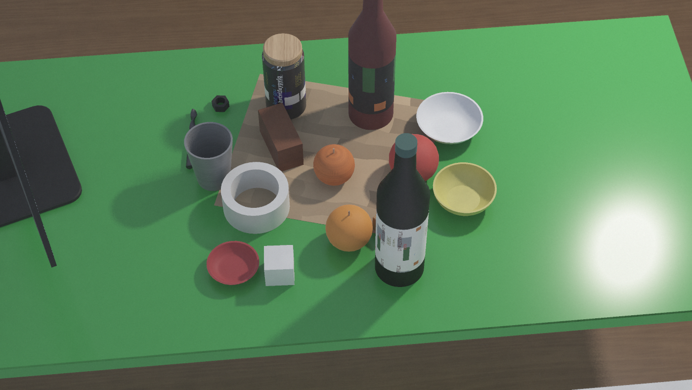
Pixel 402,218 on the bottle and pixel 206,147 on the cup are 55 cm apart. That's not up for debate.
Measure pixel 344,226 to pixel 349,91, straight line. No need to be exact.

~36 cm

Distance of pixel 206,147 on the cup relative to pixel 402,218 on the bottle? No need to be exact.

55 cm

